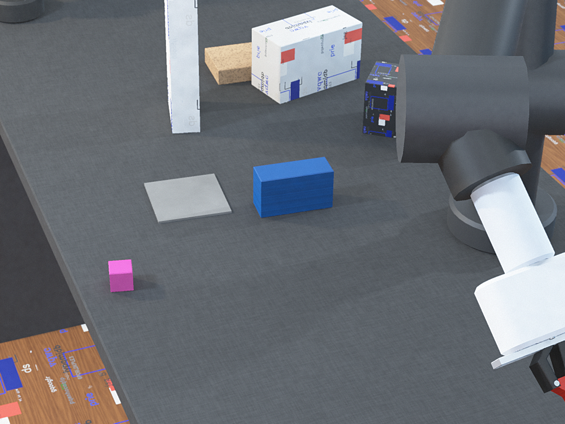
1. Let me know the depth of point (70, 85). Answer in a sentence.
I'd estimate 178.4 cm.
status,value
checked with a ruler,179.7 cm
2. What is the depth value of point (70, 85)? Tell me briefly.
179.7 cm from the camera.
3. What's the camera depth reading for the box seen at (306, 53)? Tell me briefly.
174.7 cm from the camera.
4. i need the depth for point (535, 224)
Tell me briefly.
Depth: 108.1 cm.
